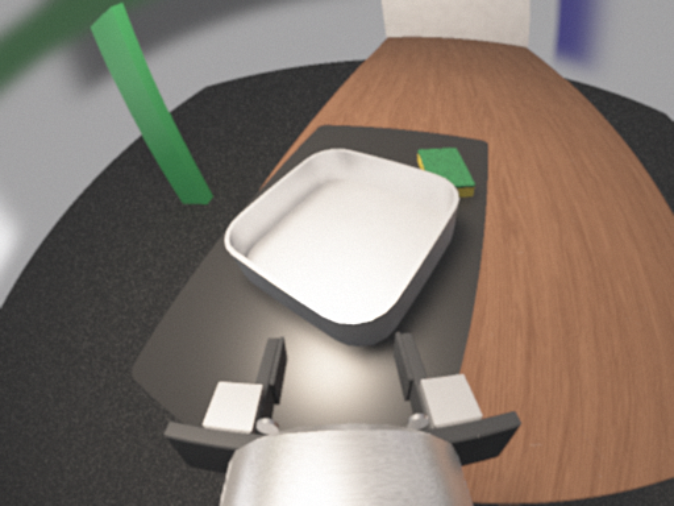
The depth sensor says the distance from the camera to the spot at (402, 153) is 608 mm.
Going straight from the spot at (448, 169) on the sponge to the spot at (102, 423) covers 2151 mm.
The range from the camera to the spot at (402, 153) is 608 mm.
